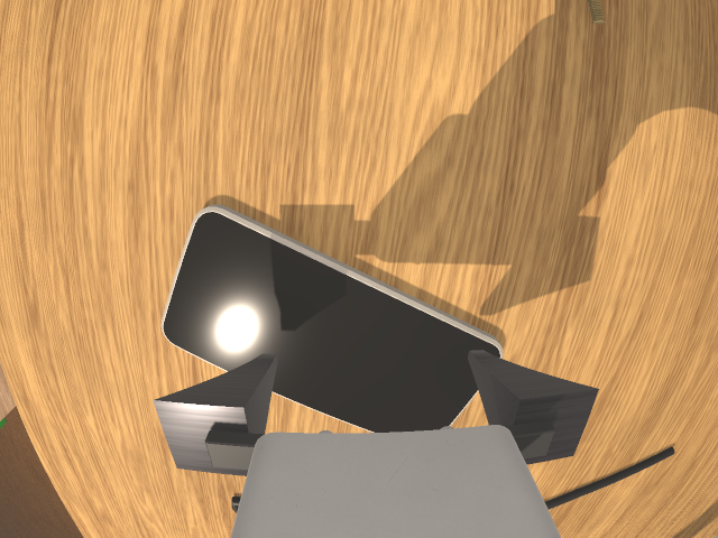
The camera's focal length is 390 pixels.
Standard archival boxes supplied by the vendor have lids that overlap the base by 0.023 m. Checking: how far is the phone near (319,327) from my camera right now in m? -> 0.17
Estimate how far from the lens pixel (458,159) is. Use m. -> 0.154
